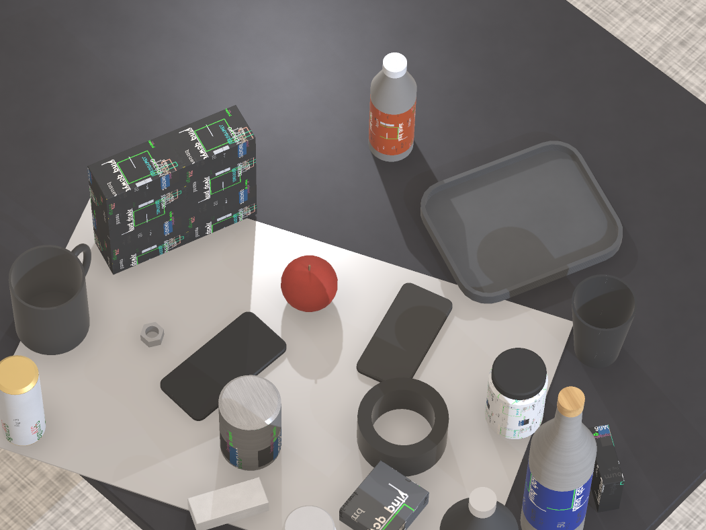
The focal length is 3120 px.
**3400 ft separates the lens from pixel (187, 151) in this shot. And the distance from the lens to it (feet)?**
About 12.4 ft, going by the photo. Is 3400 ft a typo?

